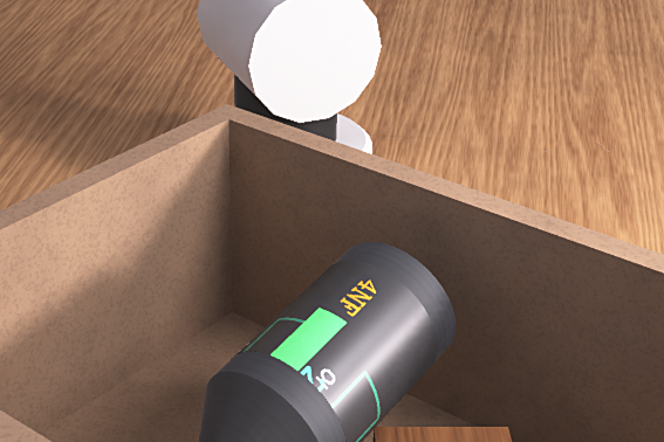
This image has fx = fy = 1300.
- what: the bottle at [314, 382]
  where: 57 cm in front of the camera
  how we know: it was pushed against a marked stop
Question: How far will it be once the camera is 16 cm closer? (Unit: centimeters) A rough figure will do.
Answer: 41 cm

